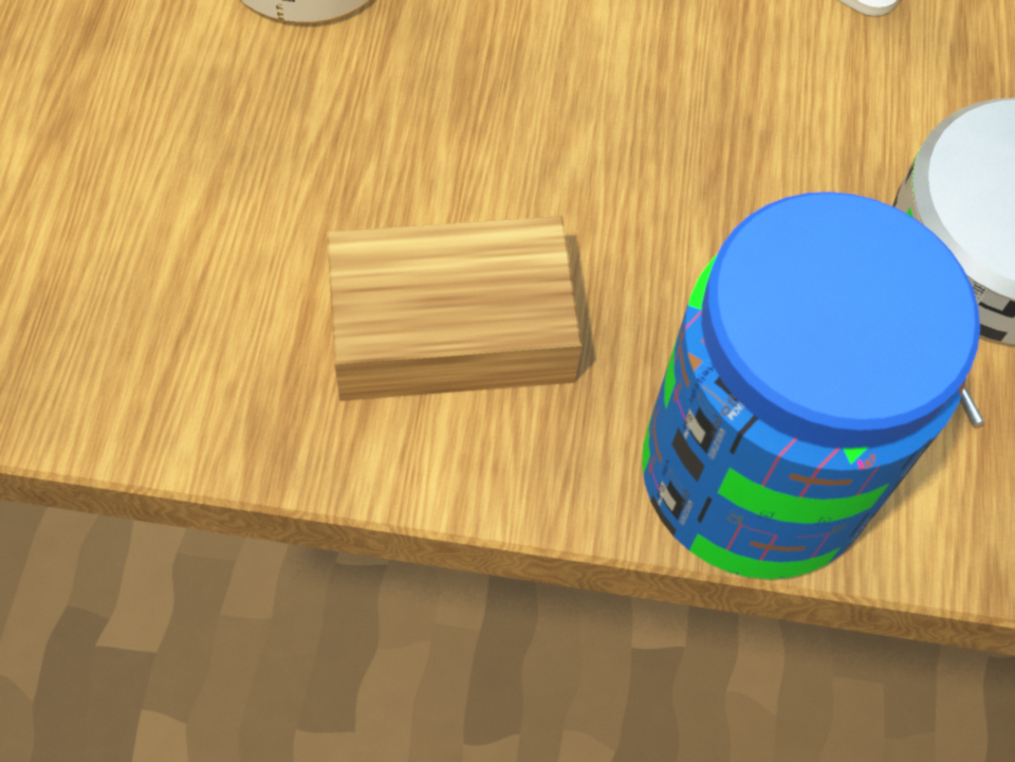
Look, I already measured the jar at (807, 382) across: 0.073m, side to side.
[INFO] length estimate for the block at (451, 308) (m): 0.078
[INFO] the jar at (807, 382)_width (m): 0.073
